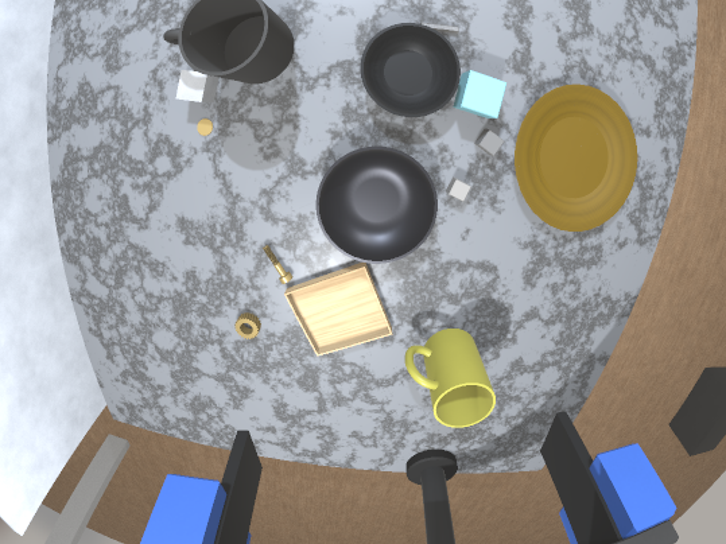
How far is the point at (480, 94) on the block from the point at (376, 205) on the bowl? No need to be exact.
6 inches
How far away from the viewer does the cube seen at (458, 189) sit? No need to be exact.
14 inches
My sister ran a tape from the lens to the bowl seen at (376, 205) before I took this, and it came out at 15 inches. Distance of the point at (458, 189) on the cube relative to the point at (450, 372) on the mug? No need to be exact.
8 inches
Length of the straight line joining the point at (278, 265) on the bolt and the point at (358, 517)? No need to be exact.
92 inches
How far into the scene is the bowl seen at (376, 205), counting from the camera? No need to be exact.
15 inches
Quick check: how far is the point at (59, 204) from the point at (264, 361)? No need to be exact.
15 inches
